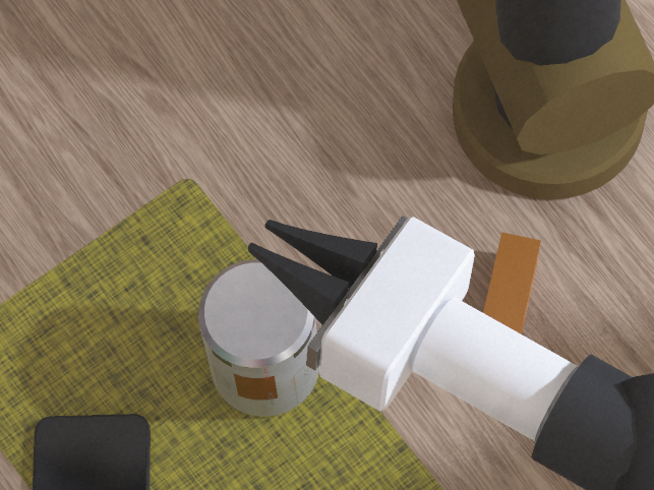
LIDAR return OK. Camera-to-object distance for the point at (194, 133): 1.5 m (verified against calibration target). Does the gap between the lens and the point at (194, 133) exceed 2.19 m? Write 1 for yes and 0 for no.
0
